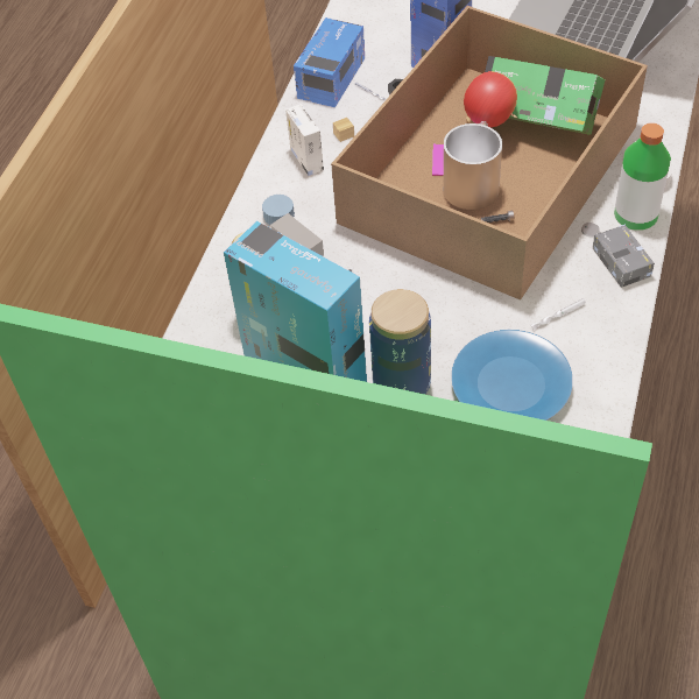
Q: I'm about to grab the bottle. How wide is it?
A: approx. 0.2 ft
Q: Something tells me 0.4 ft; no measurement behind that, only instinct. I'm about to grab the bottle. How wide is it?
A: approx. 0.2 ft
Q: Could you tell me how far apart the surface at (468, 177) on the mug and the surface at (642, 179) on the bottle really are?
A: approx. 0.8 ft
